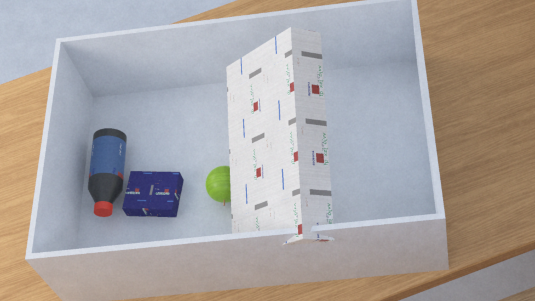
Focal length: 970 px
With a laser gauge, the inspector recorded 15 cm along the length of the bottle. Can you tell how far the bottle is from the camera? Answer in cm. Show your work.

Physical size = 15.0 cm (given)
Edge pixels: (102, 216), (111, 128)
Size in the image = sqrt((111 - 102)^2 + (216 - 128)^2) = 88 px
Distance = focal length * physical size / size in the image = 970 * 15.0 / 88 = 165.3 cm
